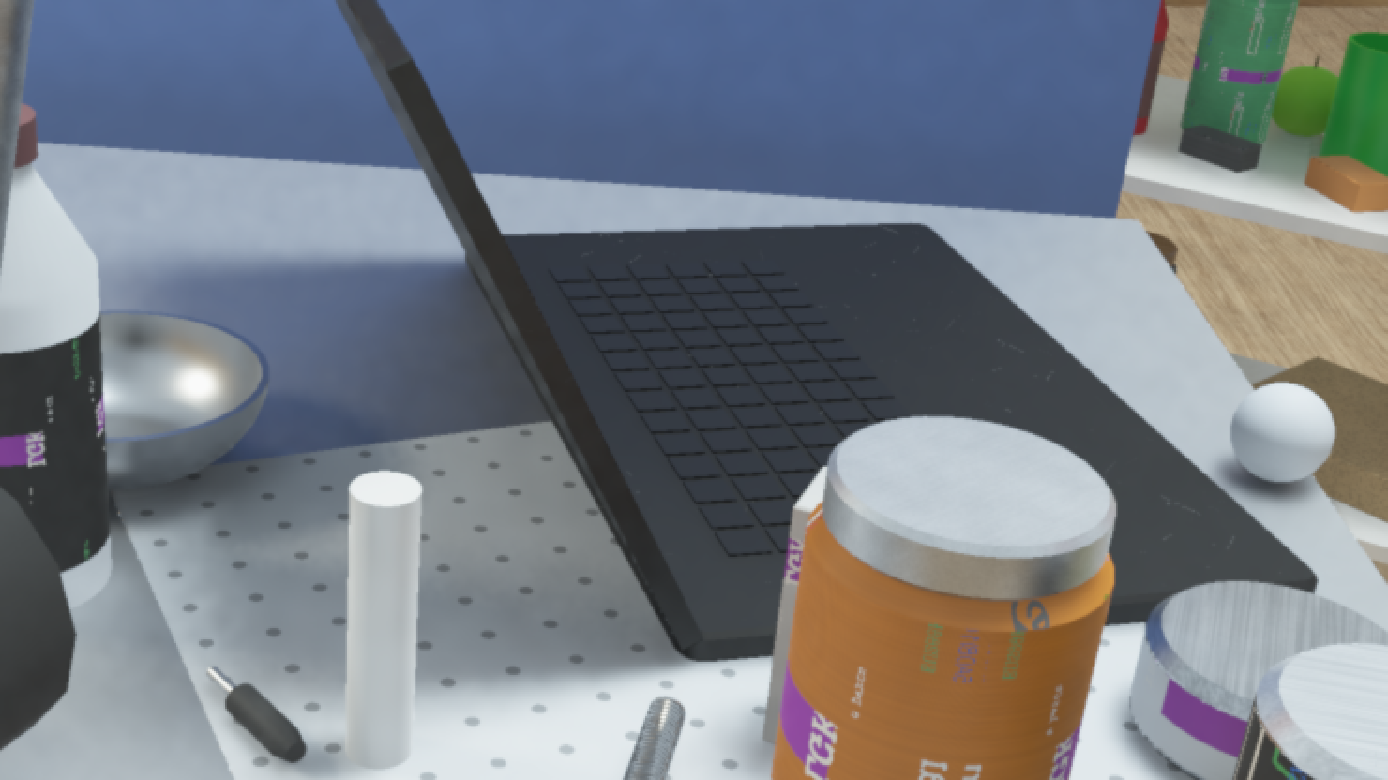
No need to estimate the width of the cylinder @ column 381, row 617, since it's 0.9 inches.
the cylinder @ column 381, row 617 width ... 0.9 inches
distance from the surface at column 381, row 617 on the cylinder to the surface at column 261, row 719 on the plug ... 2.6 inches
